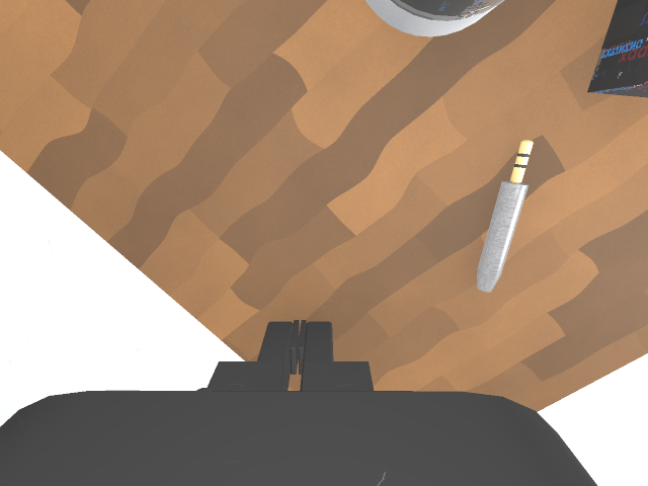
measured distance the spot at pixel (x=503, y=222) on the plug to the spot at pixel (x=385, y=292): 50 mm
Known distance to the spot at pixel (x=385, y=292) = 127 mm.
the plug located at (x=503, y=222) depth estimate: 108 mm
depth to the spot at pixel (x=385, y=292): 127 mm
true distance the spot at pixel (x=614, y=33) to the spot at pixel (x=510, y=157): 41 mm
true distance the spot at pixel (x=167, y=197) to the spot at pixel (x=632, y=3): 155 mm
